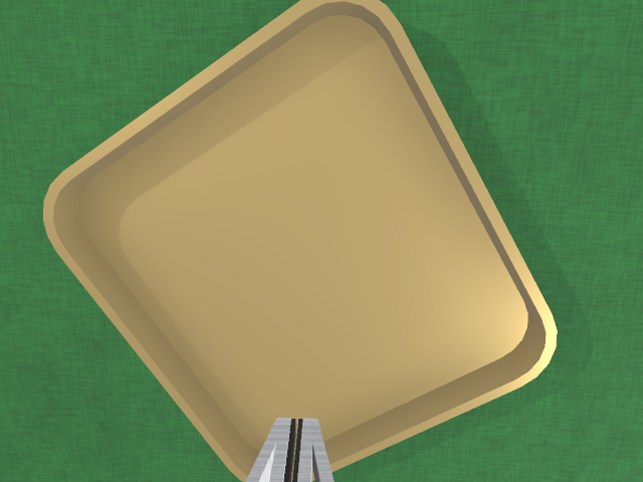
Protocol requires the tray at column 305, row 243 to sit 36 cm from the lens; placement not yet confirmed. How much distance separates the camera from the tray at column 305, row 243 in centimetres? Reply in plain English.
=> It's about 30.8 cm away.
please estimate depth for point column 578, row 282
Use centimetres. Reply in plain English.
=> The depth is 30.7 cm.
